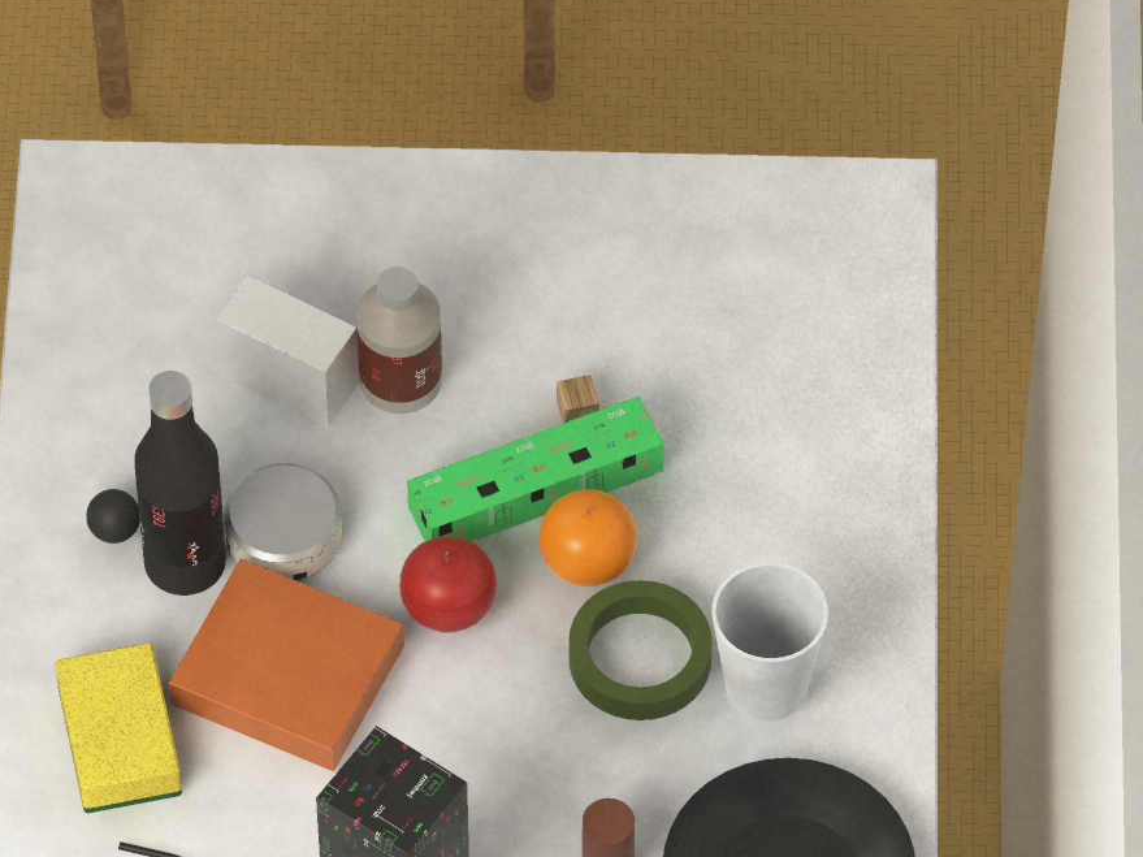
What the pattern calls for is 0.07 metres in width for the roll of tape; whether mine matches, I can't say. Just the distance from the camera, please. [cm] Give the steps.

Real size ≈ 10.3 cm
Edges: (568, 650), (711, 650)
Size in the image = 711 - 568 = 143 px
Focal length ≈ 7050 px
Distance from the camera = focal length * real size / size in the image = 7050 * 10.3 / 143 = 507.8 cm
